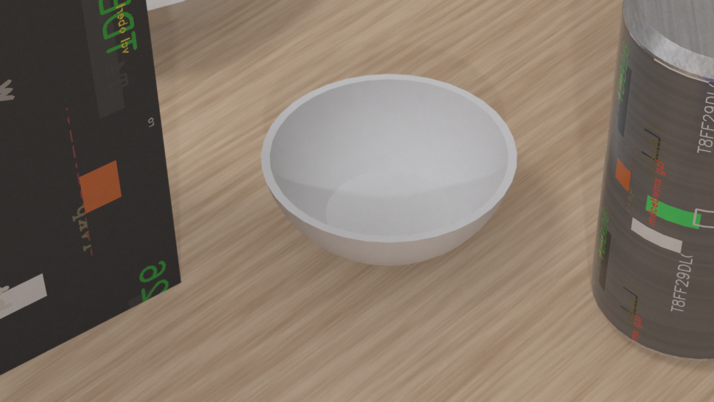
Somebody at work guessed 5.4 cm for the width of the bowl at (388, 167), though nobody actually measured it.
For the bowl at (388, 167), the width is 8.6 cm.
